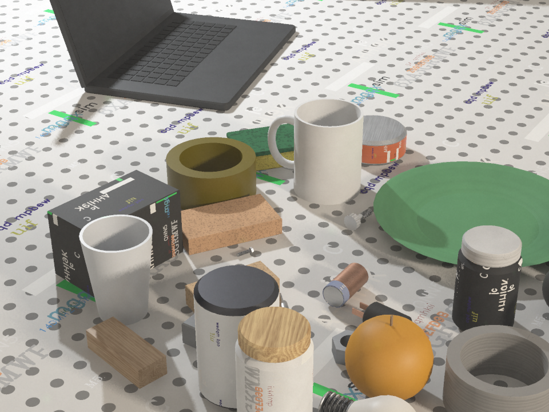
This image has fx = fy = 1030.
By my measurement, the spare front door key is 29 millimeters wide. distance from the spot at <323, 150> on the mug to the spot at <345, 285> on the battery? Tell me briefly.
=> Looks like 210 millimeters.
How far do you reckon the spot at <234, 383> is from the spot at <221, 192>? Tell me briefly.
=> Around 349 millimeters, point to point.
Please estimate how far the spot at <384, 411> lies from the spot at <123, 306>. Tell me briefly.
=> Approximately 303 millimeters.
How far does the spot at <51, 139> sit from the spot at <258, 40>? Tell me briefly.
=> About 431 millimeters apart.
